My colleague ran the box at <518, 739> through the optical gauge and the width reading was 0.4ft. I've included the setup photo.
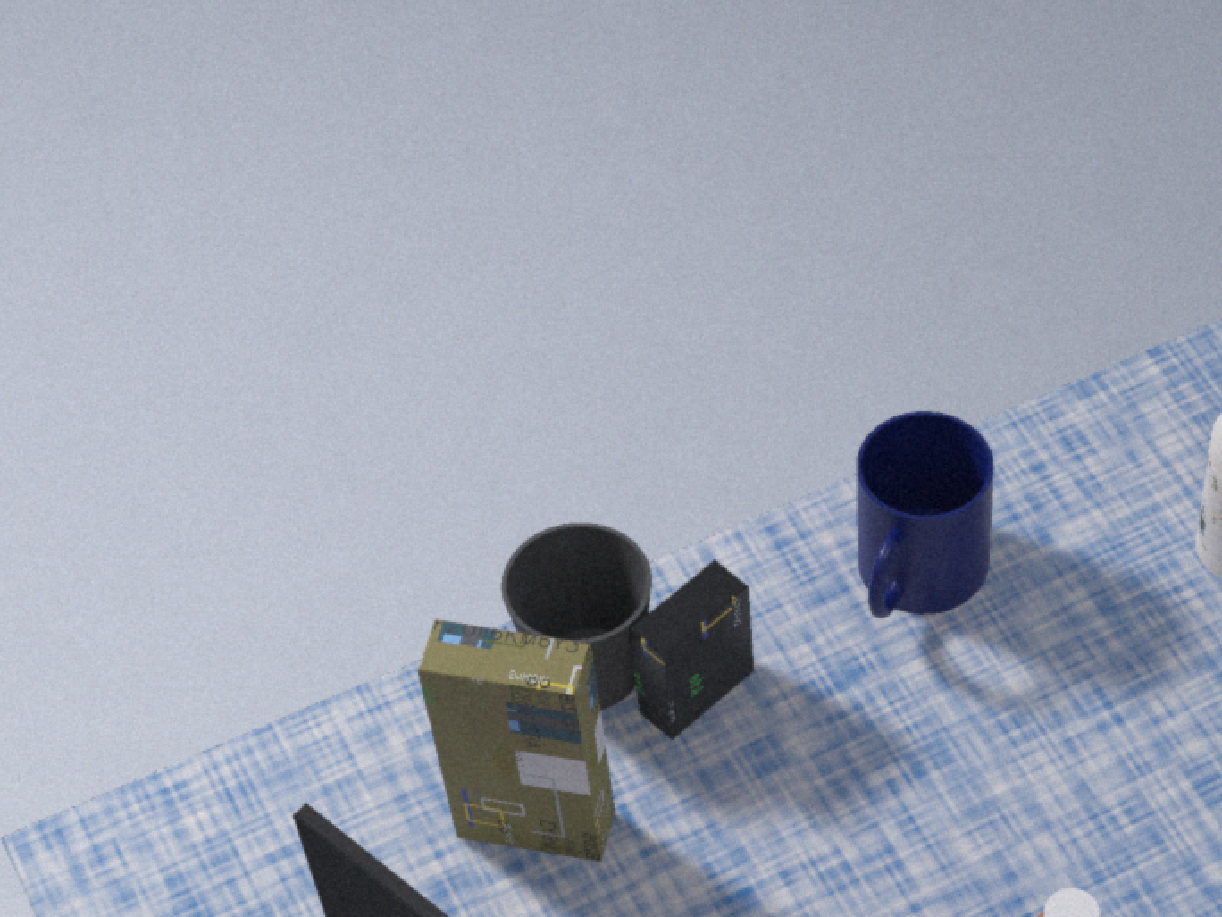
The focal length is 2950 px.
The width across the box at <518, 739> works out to 0.4ft.
